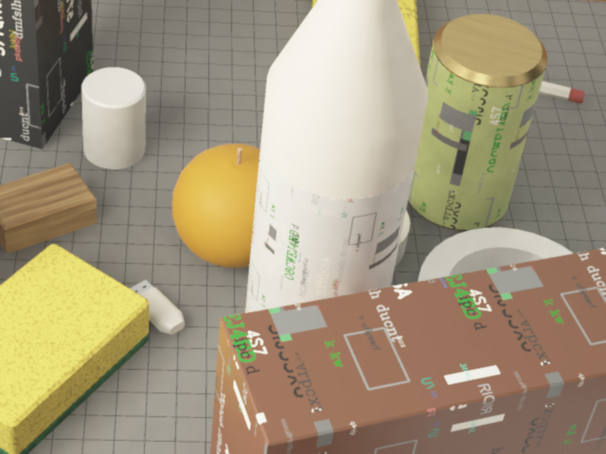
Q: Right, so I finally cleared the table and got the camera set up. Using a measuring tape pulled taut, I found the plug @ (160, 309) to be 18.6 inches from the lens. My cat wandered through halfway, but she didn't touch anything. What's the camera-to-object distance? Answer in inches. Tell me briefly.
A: I'll go with the given 18.6 inches.
